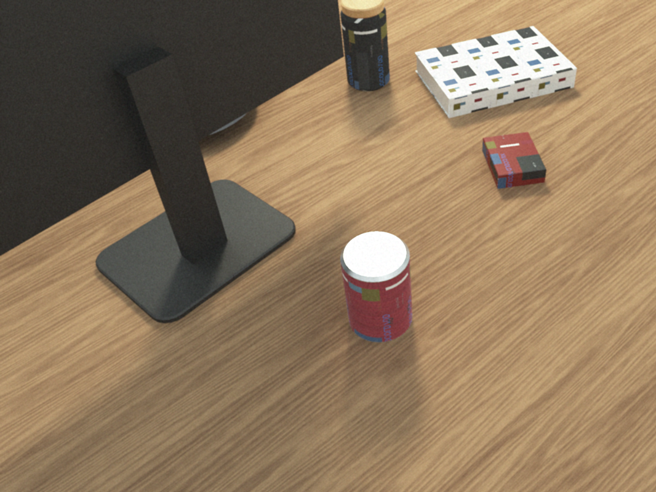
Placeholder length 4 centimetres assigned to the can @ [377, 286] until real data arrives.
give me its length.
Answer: around 12.4 centimetres
